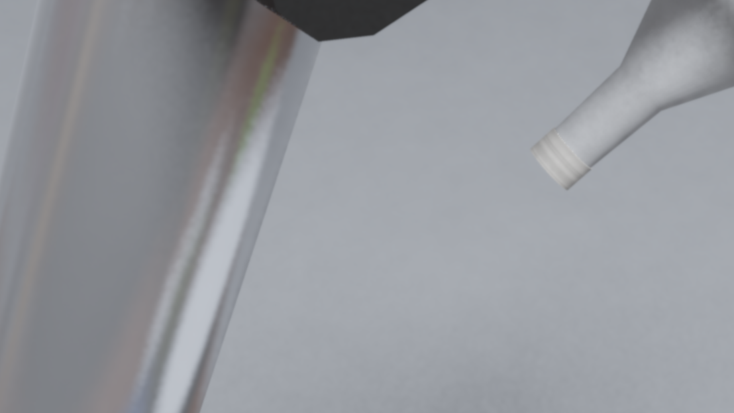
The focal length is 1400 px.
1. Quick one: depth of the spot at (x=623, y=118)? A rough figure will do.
around 72 cm
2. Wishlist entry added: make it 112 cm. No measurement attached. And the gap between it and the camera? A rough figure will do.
around 72 cm
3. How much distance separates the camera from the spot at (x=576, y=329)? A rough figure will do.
around 183 cm
